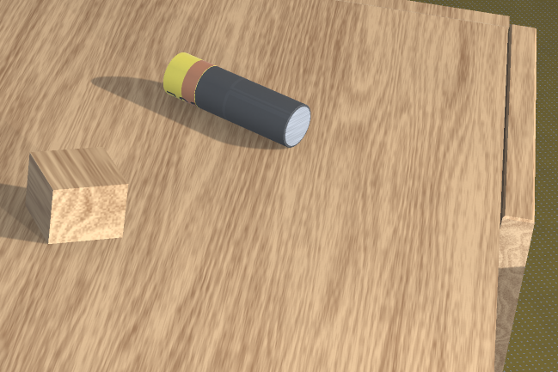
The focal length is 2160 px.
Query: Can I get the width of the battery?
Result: Edge to edge, the battery spans 2 cm.
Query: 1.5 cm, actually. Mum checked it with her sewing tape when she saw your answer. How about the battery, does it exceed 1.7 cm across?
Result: no
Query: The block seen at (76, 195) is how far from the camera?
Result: Relative to the camera, the block seen at (76, 195) sits at a depth of 64.5 cm.
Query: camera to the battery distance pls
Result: The depth at the battery is 72.3 cm.
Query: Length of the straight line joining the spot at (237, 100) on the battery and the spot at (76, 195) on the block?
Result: The distance from the spot at (237, 100) on the battery to the spot at (76, 195) on the block is 9.9 cm.
